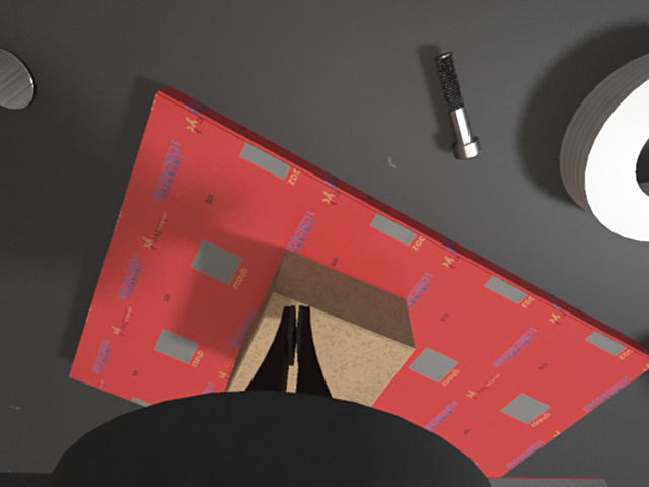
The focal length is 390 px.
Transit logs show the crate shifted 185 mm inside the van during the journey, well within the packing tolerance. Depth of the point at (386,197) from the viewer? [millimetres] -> 160 mm
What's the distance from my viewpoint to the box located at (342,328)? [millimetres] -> 139 mm
